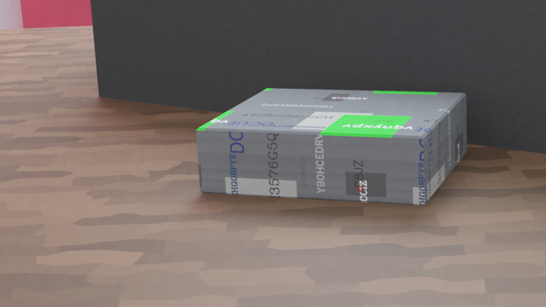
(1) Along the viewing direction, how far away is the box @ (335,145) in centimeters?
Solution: 41.6cm
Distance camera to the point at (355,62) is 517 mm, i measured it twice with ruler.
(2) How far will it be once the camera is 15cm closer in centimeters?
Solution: 36.7cm
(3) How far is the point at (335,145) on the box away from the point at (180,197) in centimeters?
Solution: 6.3cm
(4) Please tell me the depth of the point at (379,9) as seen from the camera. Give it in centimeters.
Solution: 50.3cm
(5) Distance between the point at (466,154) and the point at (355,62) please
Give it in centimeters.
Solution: 7.2cm
